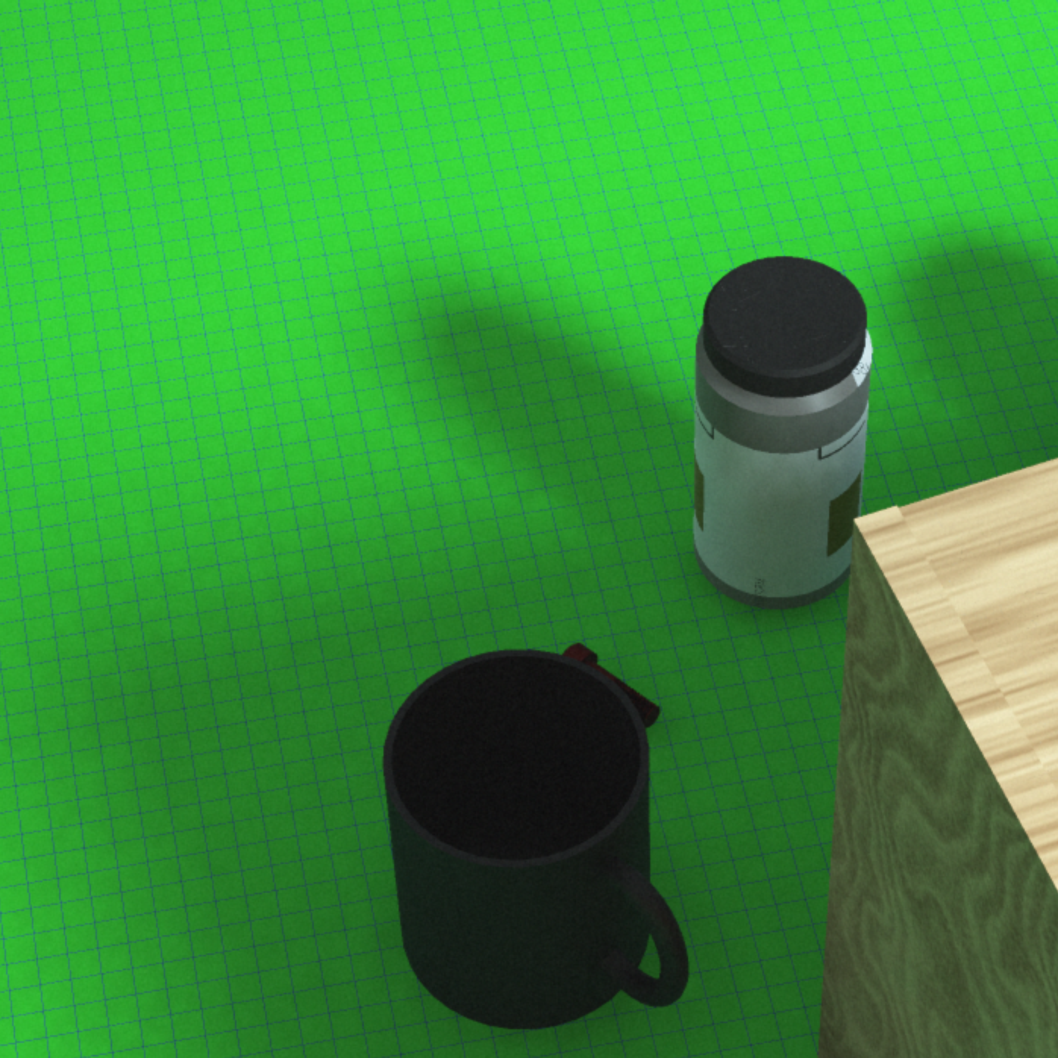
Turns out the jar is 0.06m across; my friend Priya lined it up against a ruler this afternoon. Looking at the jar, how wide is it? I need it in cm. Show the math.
Physical size: about 6.0 cm (from the question)
Answer: 6.0 cm
